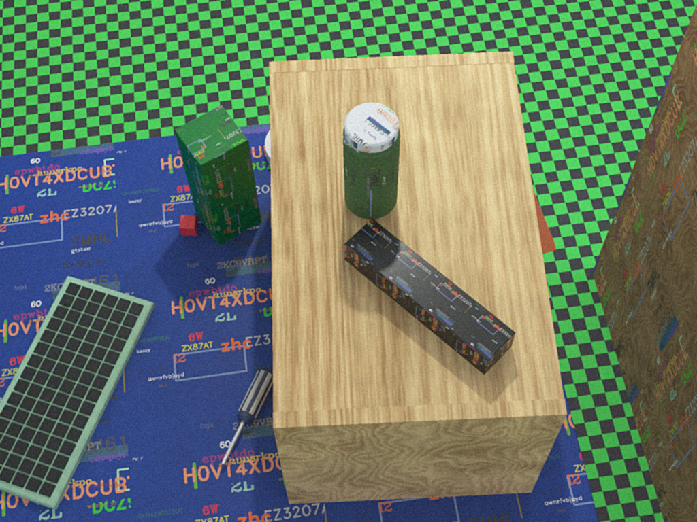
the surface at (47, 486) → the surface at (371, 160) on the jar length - 60 cm
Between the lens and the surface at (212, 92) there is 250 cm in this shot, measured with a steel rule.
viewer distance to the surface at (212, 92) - 250 cm
